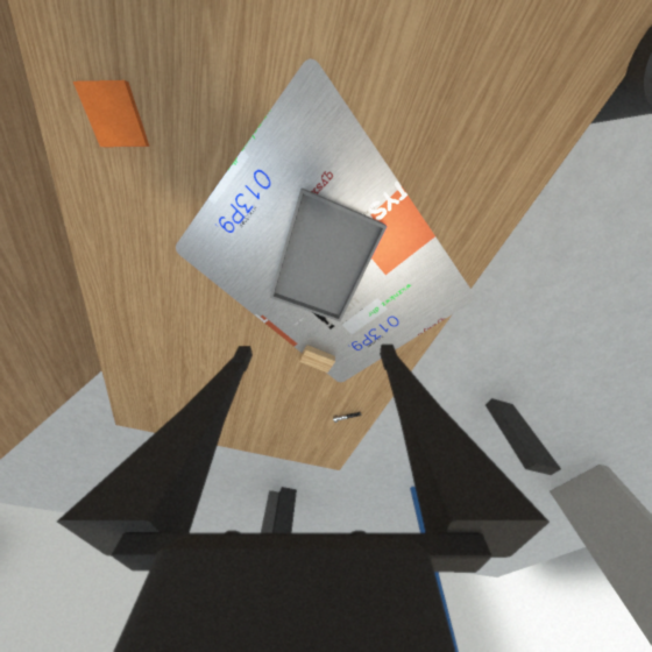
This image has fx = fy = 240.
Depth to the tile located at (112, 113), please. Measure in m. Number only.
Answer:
0.271
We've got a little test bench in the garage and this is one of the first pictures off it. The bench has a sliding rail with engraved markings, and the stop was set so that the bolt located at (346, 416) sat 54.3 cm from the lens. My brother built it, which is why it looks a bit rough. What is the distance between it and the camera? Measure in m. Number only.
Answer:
0.543
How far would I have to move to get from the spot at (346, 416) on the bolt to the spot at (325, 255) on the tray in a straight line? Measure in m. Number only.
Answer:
0.362
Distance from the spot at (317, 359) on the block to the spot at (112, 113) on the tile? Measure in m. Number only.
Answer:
0.407
